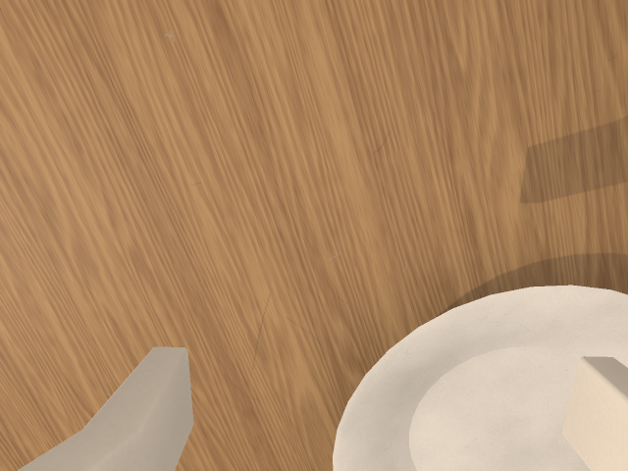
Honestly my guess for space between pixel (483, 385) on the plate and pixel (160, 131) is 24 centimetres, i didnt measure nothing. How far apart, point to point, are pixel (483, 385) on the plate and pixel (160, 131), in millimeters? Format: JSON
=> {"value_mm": 185}
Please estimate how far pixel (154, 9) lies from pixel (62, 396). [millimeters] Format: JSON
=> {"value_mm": 188}
